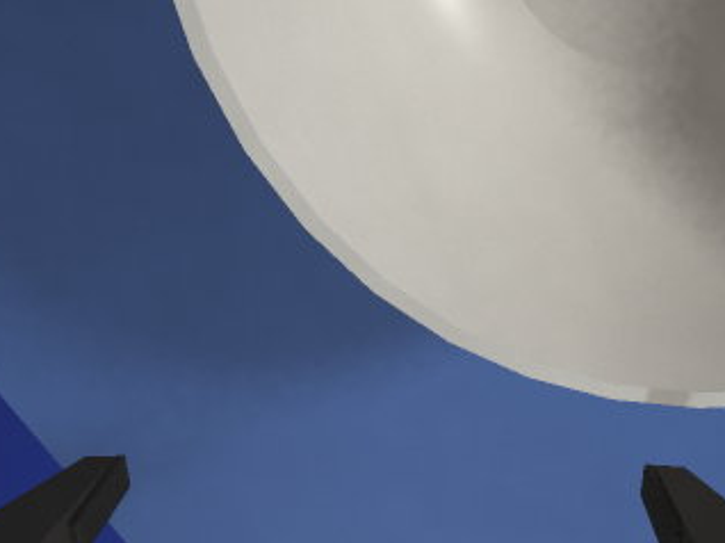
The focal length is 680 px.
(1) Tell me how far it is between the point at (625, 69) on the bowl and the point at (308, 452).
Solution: 136 millimetres
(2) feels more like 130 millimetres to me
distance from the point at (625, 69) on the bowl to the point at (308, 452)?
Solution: 136 millimetres
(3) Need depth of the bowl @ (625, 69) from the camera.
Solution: 149 millimetres
